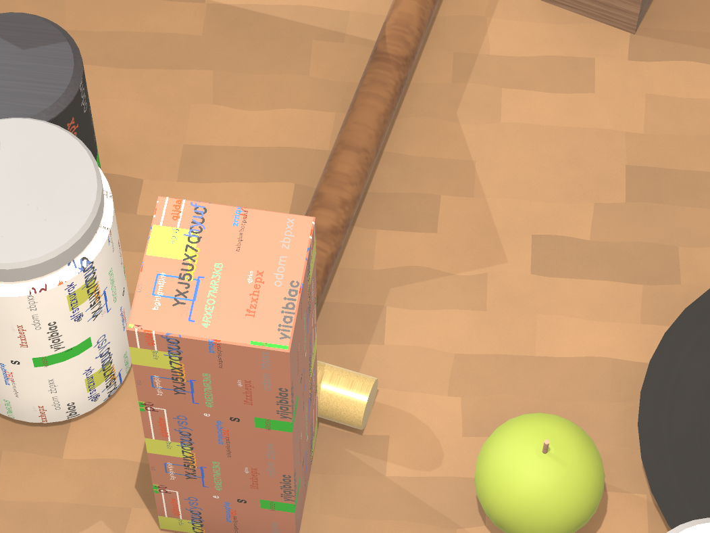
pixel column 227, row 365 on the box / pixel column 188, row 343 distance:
0.8 in
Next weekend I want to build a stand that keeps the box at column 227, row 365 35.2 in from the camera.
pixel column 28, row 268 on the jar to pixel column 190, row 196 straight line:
8.2 in
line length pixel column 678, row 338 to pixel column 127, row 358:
11 in
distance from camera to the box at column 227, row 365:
33.3 in
